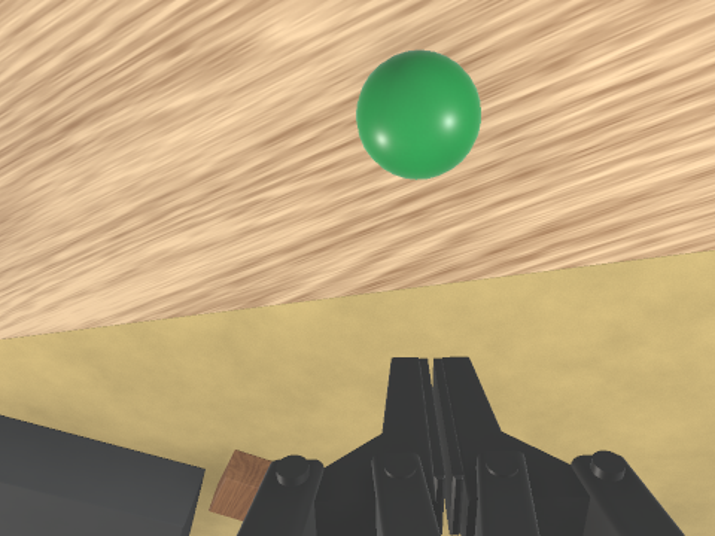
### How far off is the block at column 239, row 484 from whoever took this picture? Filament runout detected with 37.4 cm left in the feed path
37.6 cm

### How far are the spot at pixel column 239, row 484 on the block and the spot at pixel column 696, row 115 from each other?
33.2 cm

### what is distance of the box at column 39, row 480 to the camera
37.7 cm

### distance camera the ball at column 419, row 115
17.4 cm

